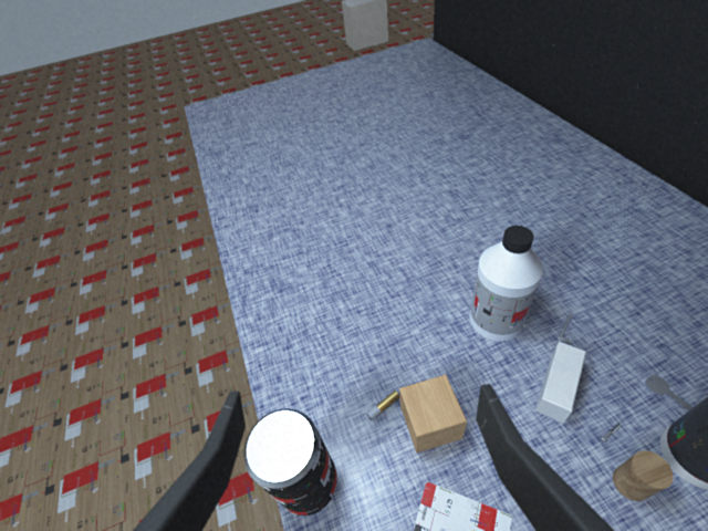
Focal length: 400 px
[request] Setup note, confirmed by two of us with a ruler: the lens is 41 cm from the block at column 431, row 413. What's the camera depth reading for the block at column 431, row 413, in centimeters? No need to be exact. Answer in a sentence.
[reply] Measured from the camera, the block at column 431, row 413 is 41 cm away.
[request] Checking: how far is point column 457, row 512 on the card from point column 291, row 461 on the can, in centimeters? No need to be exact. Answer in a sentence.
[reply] In the real scene, point column 457, row 512 on the card and point column 291, row 461 on the can are separated by 19 cm, point to point.
